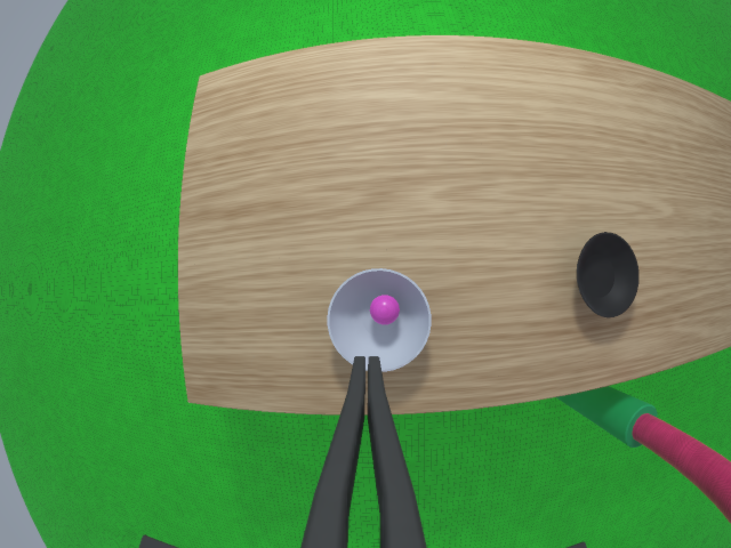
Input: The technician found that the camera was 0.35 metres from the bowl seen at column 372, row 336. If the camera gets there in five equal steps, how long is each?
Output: 0.07 metres.
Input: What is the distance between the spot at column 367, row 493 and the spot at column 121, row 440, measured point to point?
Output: Approximately 0.994 metres.
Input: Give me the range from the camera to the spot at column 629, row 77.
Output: Approximately 0.331 metres.
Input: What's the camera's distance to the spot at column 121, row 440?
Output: Approximately 0.908 metres.
